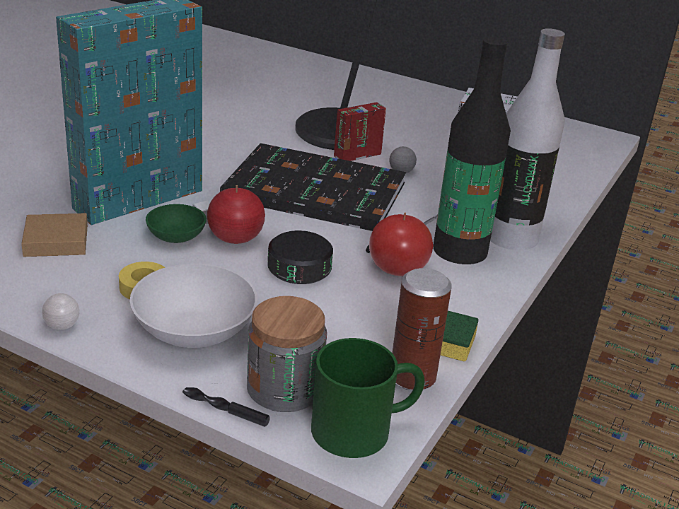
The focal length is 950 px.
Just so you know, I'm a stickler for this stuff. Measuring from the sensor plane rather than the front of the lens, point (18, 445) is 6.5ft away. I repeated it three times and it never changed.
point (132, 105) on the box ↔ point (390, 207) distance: 1.3ft.
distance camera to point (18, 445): 6.5ft.
